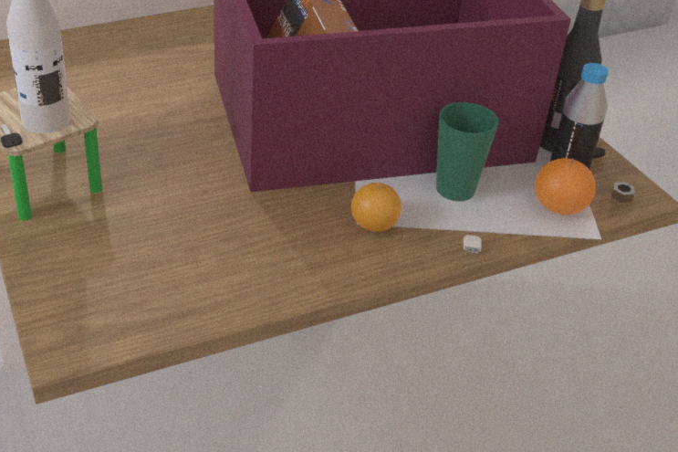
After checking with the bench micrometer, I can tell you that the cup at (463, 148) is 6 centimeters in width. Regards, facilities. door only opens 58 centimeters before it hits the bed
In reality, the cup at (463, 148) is 6 centimeters wide.
